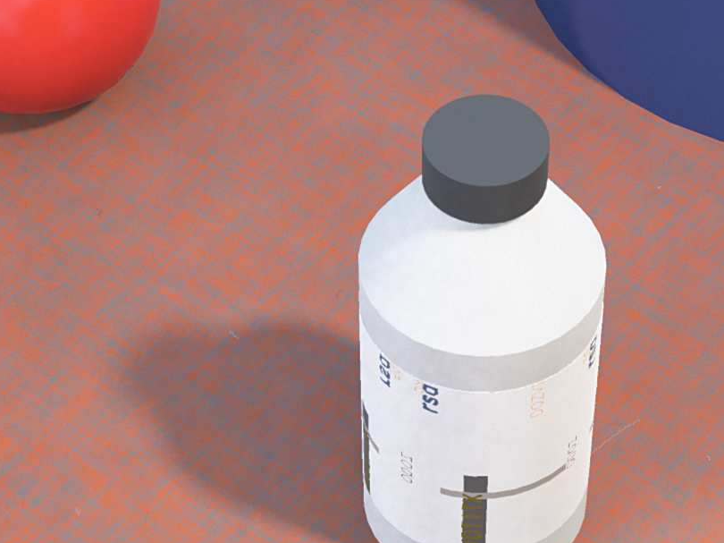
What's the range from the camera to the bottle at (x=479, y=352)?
It's roughly 62 centimeters from the lens.
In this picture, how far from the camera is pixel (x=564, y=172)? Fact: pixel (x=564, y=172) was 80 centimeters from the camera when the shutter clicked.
The answer is 80 centimeters.
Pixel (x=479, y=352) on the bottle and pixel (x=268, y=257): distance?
It comes to 16 centimeters.
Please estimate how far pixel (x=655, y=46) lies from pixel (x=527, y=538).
It comes to 18 centimeters.
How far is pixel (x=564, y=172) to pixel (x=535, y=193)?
Straight line: 19 centimeters.
